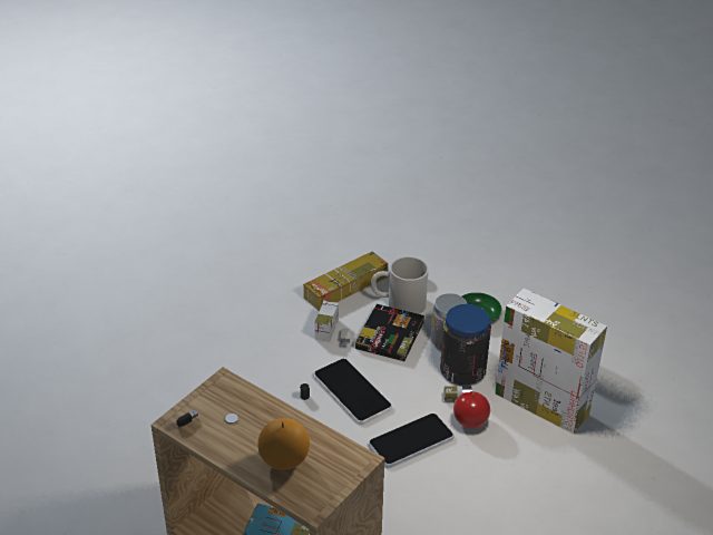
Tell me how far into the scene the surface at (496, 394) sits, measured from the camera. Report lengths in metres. Approx. 2.01 meters.
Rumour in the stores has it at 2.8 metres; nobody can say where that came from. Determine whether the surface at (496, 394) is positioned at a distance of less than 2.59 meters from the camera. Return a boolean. True
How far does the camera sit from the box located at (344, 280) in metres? Approx. 2.21 meters.
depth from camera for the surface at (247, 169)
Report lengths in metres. Approx. 2.59 meters.
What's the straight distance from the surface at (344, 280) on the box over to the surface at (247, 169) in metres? Approx. 0.52 meters.
